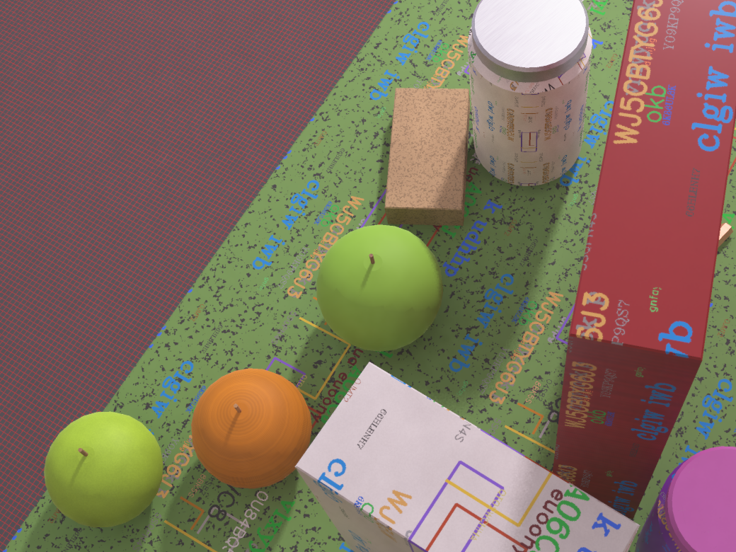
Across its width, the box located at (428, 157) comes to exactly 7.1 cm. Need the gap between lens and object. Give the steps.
Physical span = 7.1 cm (as stated)
Endpoints: (389, 154), (466, 158)
Span in the image = sqrt((466 - 389)**2 + (158 - 154)**2) = 77 px
Focal length ~ 1100 px
Distance = focal length * physical span / span in the image = 1100 * 7.1 / 77 = 101.4 cm
